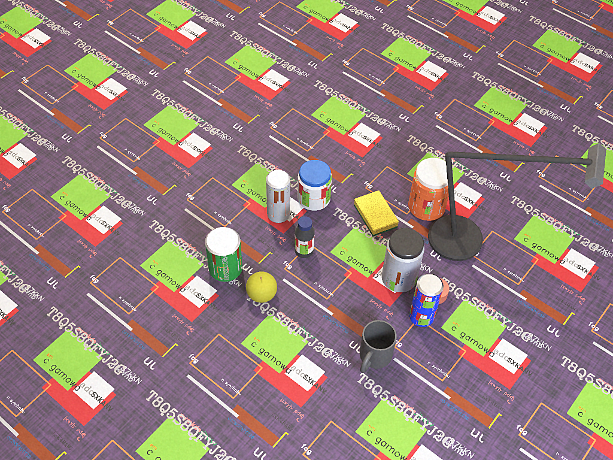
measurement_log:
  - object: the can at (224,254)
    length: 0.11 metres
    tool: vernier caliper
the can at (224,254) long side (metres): 0.11
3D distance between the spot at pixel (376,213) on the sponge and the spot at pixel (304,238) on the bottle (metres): 0.18
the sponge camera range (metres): 1.66
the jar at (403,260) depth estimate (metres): 1.49
